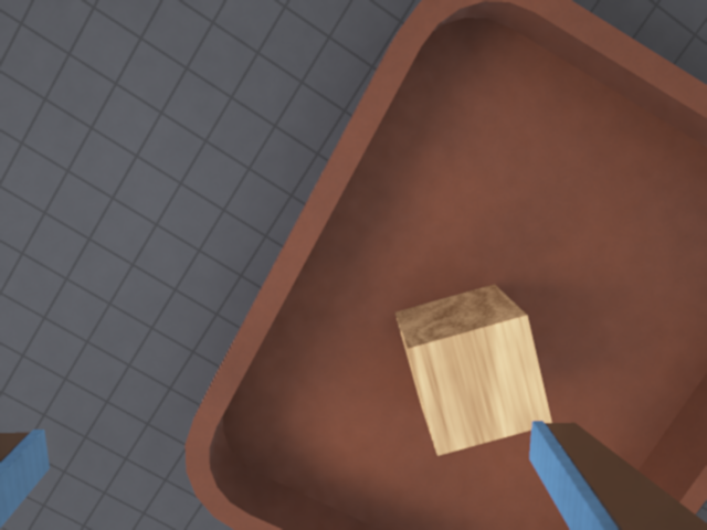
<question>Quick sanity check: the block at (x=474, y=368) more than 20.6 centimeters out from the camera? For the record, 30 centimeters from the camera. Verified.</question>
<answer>yep</answer>
